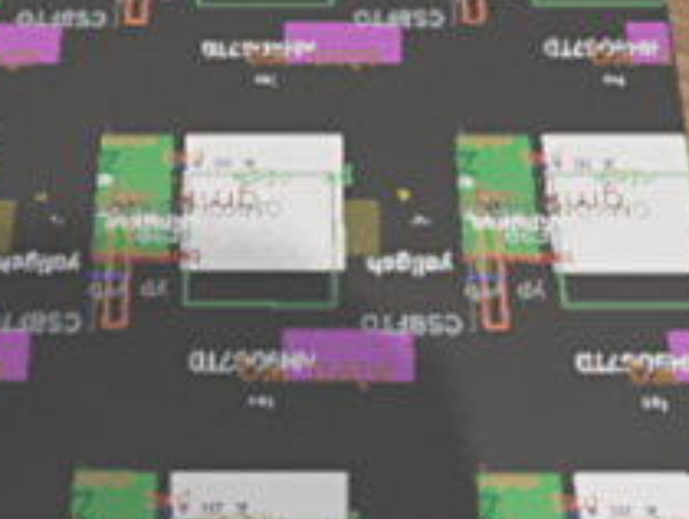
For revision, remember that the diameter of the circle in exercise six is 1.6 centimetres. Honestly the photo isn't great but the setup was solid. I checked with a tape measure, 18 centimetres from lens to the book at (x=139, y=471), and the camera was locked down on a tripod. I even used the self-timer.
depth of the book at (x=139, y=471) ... 18 centimetres.
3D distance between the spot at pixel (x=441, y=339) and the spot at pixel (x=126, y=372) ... 5 centimetres.
